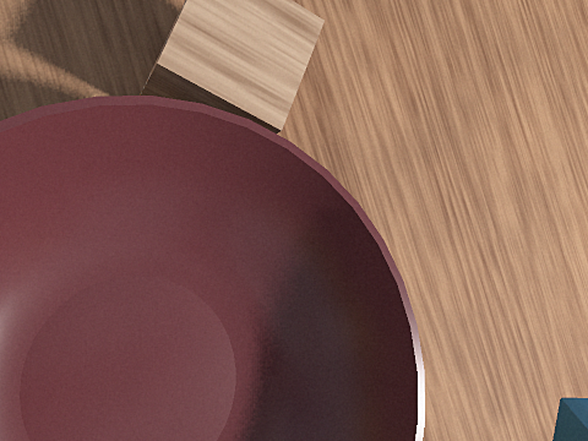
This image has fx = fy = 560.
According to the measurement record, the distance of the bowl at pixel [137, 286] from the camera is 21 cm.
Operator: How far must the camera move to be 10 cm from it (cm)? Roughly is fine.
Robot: 11 cm.
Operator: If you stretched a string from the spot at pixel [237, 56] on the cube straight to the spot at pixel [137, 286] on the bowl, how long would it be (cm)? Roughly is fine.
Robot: 9 cm.
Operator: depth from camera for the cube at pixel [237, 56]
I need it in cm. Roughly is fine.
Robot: 19 cm.
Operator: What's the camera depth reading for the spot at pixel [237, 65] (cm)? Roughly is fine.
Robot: 19 cm.
